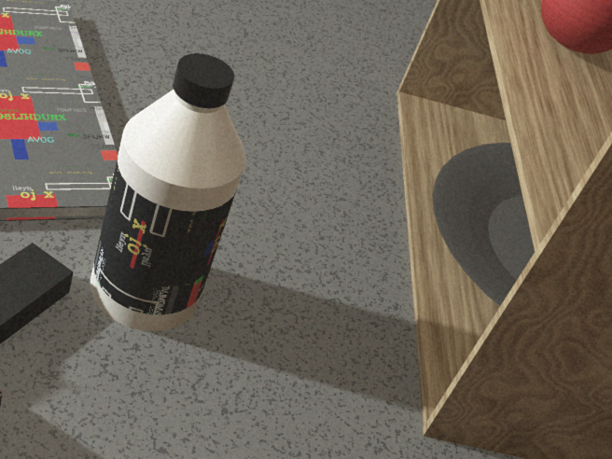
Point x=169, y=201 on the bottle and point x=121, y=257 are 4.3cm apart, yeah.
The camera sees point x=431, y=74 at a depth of 63.8cm.
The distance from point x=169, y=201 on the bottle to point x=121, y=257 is 4.3cm.
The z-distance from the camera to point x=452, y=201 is 55.7cm.
